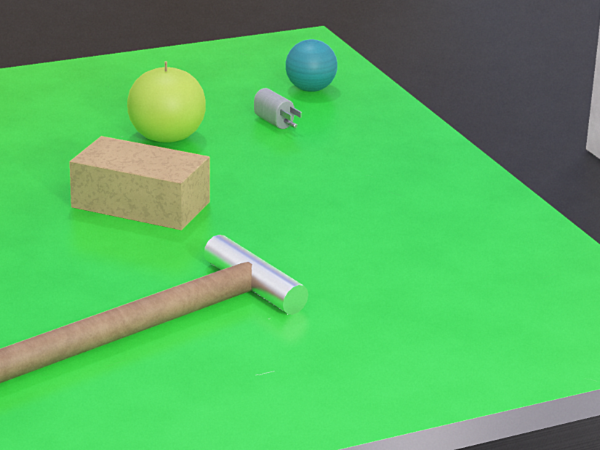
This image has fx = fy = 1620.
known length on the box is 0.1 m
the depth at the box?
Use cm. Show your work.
Real size = 10.0 cm (as stated)
Edge pixels: (70, 169), (208, 195)
Size in the image = sqrt((208 - 70)^2 + (195 - 169)^2) = 140 px
Distance = focal length * real size / size in the image = 1620 * 10.0 / 140 = 115.7 cm
